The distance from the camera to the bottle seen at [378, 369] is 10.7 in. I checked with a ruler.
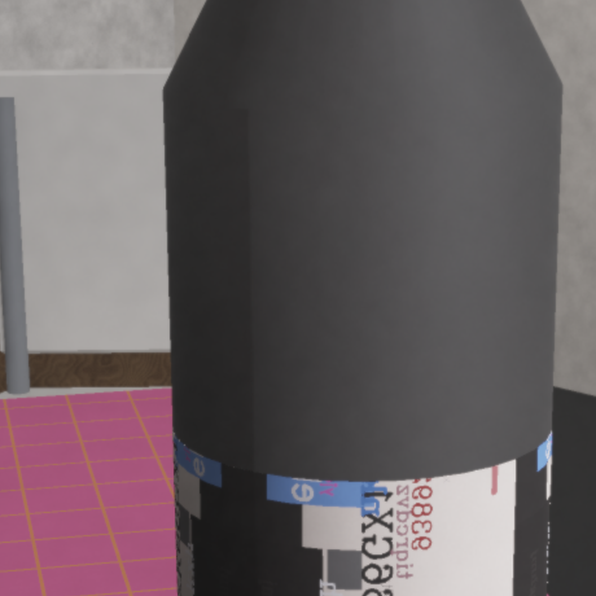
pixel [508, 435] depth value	11.2 in
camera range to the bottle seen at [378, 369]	10.7 in
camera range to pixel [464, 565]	11.1 in
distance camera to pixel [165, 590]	20.7 in
